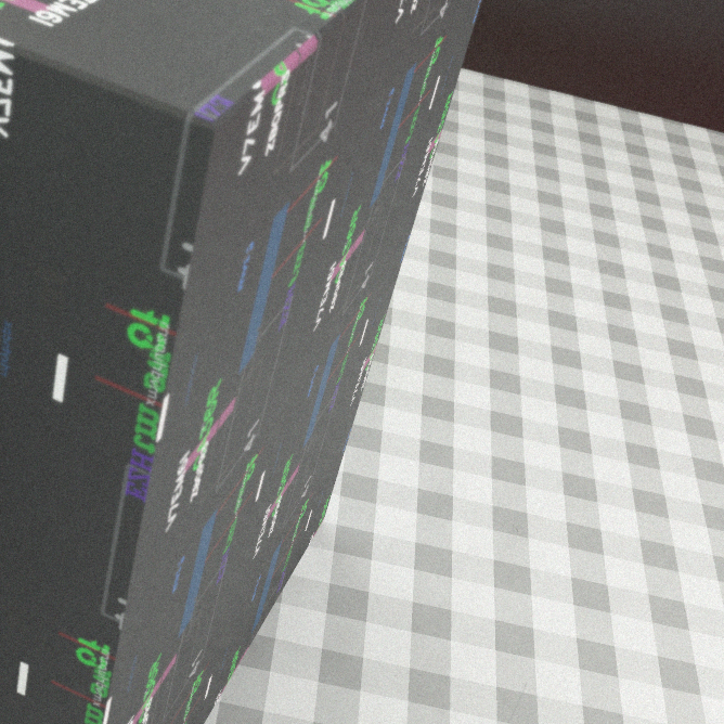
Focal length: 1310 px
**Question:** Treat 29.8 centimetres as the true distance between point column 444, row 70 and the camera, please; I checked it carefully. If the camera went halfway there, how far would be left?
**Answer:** 14.9 centimetres.

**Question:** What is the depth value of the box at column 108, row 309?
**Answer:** 17.9 centimetres.

